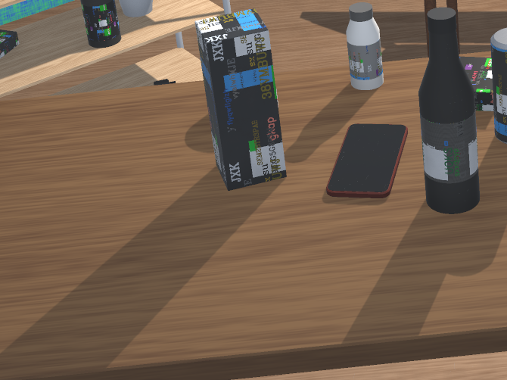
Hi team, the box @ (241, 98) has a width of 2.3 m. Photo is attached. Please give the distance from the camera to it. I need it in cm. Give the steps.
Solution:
2.3 m can't be right, so I'll go by the picture.
Physical span ≈ 7.7 cm
Edge pixels: (207, 104), (276, 94)
Apparent span = √((276 − 207)² + (104 − 94)²) = 70 px
Focal length ≈ 1420 px
Distance from the camera = focal length × physical span / apparent span = 1420 × 7.7 / 70 = 156.2 cm
